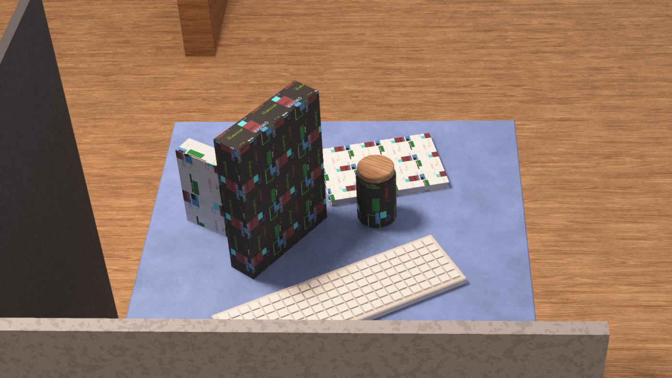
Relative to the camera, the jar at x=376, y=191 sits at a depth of 2.13 meters.
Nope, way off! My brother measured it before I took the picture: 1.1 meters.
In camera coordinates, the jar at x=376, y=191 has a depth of 1.1 meters.
